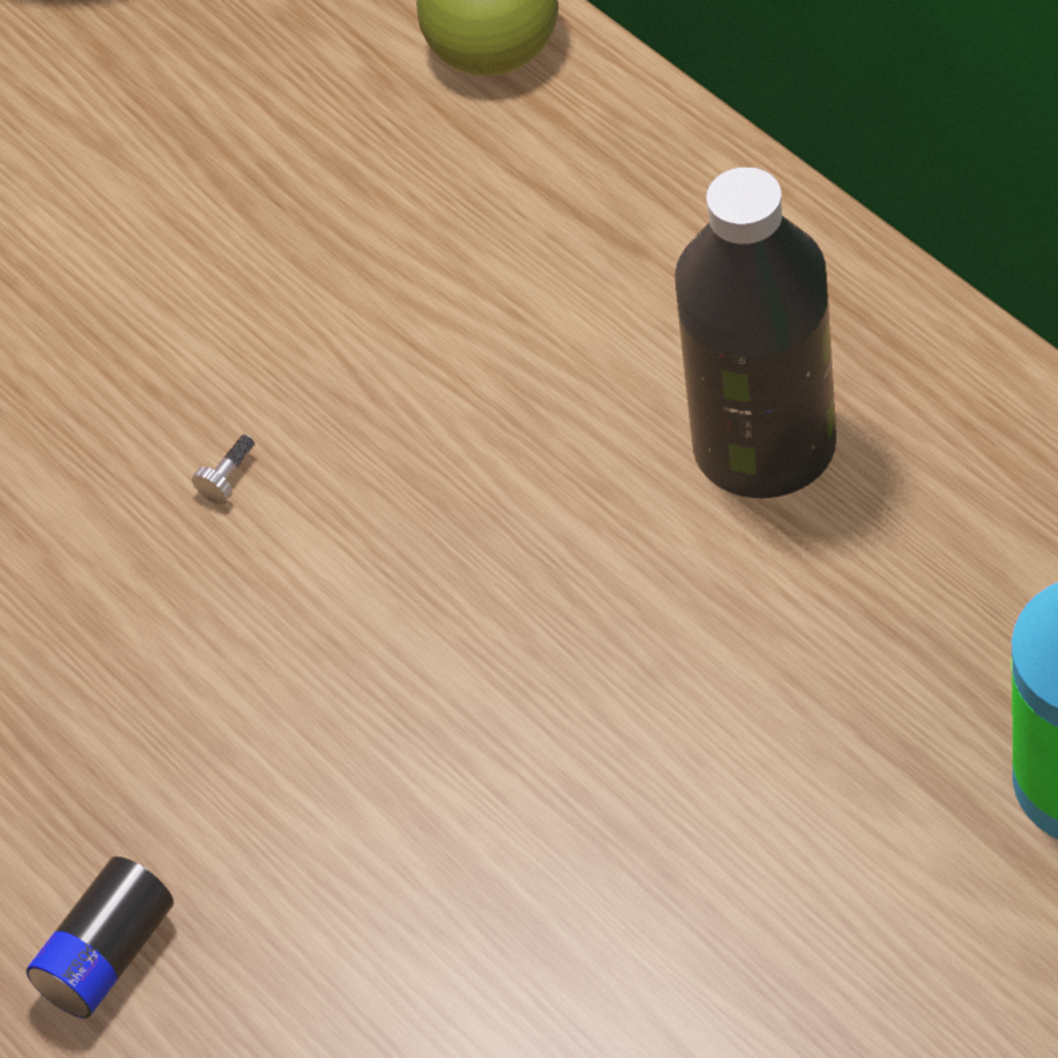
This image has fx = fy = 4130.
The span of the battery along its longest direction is 0.07 m.
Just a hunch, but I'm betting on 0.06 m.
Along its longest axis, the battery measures 0.07 m.
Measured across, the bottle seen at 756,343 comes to 0.06 m.
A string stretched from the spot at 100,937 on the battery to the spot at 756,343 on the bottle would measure 0.37 m.
